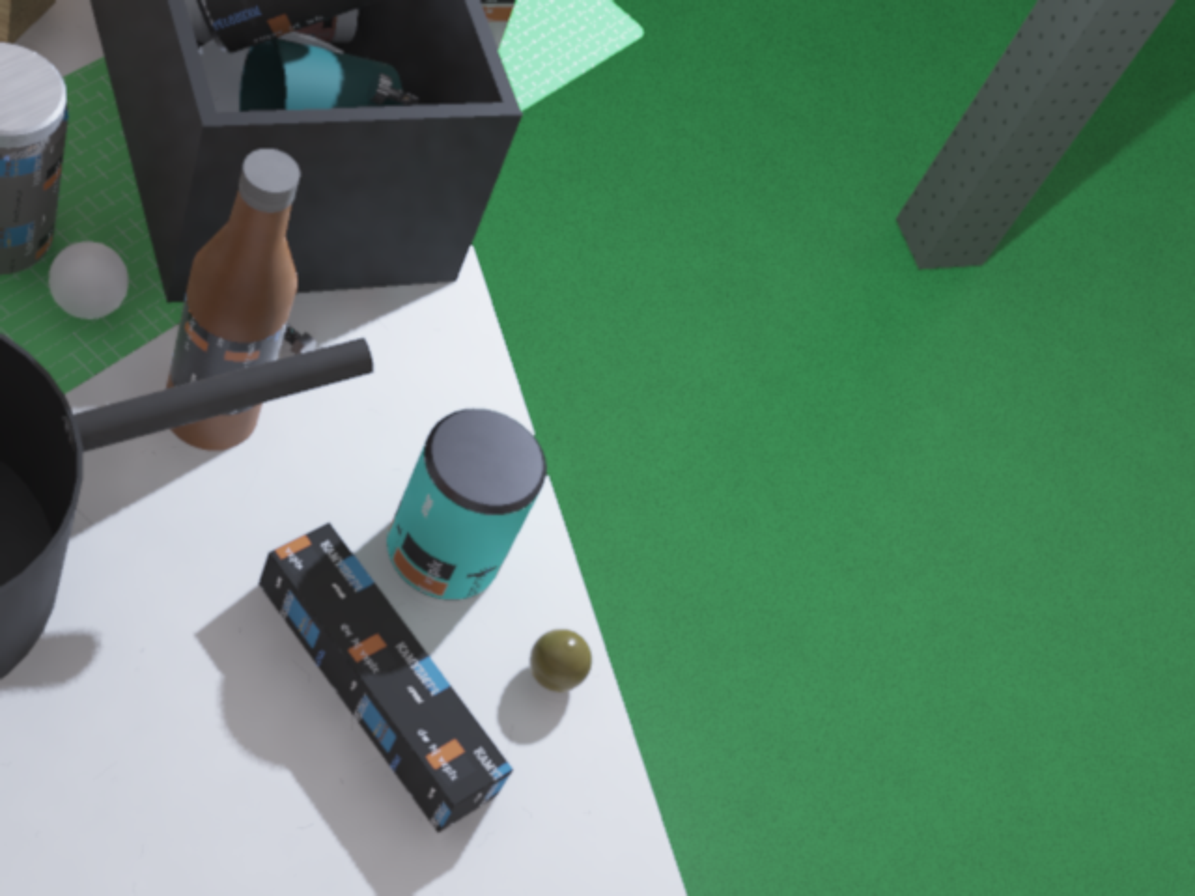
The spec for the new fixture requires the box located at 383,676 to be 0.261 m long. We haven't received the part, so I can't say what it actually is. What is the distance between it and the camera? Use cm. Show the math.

Real size ≈ 19.0 cm
Edge pixels: (288, 542), (478, 805)
Size in pixels = √((478 - 288)² + (805 - 542)²) = 324 px
Focal length ≈ 1970 px
Depth = focal length × real size / size in pixels = 1970 × 19.0 / 324 = 115.5 cm
